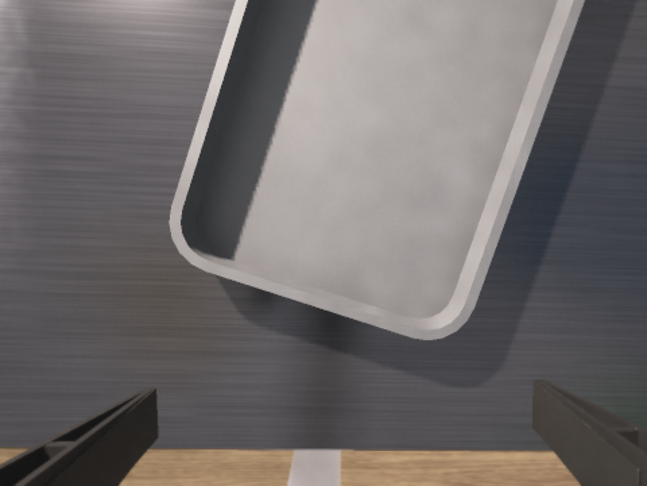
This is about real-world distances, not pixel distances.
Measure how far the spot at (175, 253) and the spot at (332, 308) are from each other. about 3.1 inches
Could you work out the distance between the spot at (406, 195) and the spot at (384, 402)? about 4 inches
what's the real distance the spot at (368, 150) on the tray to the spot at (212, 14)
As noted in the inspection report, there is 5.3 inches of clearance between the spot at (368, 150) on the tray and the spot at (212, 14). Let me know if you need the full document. 5.3 inches
